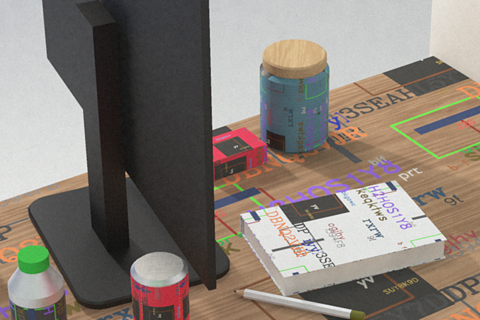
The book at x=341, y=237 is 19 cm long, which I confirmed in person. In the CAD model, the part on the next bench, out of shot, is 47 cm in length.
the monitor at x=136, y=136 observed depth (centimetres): 159
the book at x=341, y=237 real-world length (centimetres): 19
